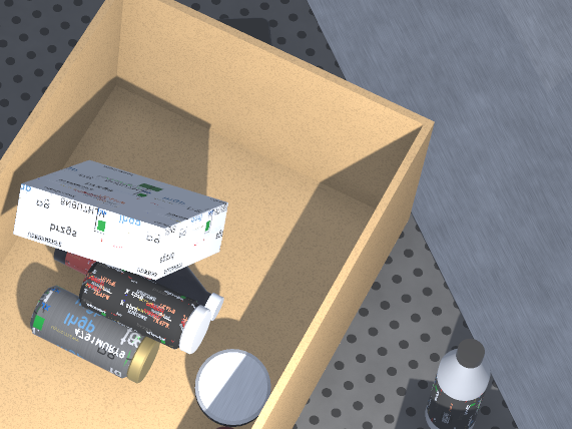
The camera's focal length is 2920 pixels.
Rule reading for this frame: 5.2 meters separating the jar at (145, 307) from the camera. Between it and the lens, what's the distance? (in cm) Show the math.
Depth: about 520.0 cm, as given
Answer: 520.0 cm
